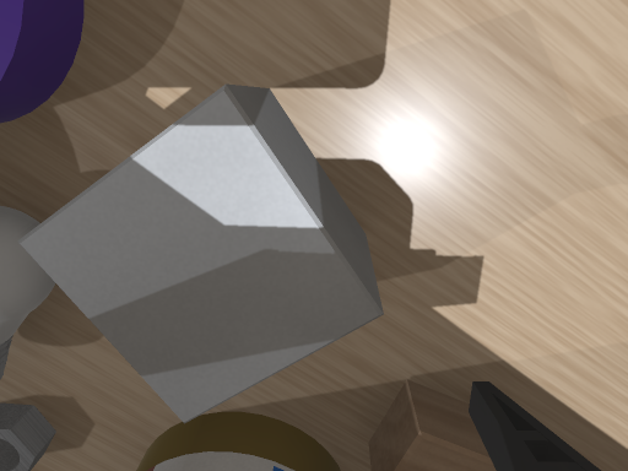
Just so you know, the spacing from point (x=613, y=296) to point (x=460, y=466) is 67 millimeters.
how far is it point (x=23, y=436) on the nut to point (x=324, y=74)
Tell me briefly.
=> 150 millimeters
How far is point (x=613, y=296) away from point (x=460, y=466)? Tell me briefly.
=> Straight line: 67 millimeters.
